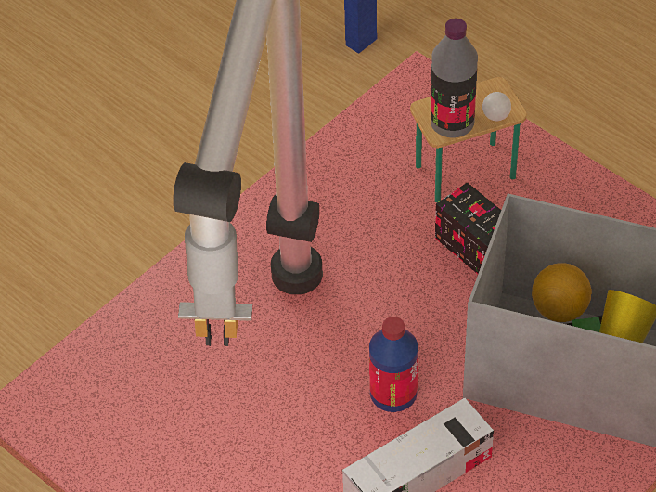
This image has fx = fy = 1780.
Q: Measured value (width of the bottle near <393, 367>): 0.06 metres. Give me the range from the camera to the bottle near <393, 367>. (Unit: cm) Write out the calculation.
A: True span = 6.0 cm, as given
Edge pixels: (369, 364), (417, 364)
Apparent span = 417 − 369 = 48 px
Distance from the camera = focal length × true span ÷ apparent span = 1780 × 6.0 ÷ 48 = 222.5 cm
